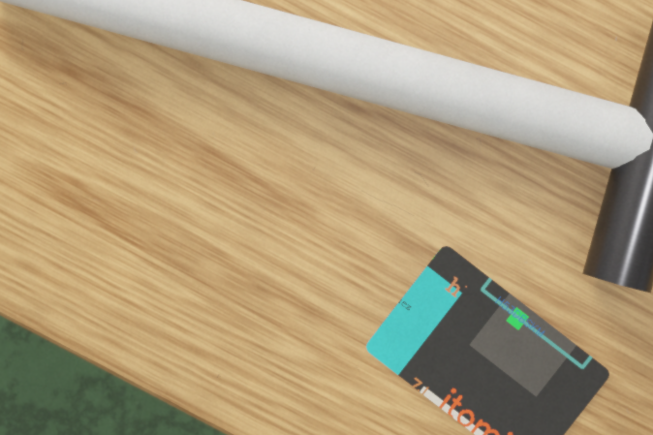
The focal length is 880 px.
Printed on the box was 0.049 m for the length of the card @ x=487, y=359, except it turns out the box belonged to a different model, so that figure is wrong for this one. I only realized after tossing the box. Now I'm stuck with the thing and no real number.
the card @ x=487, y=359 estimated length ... 0.086 m.
